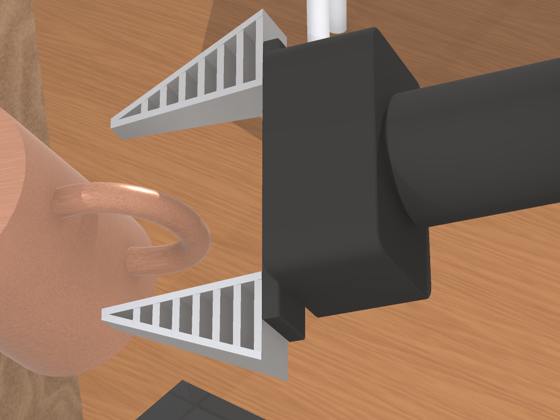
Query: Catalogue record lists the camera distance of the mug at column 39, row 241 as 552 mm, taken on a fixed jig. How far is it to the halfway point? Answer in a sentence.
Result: Going by the figure you gave, it's 276 mm.
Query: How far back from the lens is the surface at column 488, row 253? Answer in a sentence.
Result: The camera sees the surface at column 488, row 253 at a depth of 2146 mm.
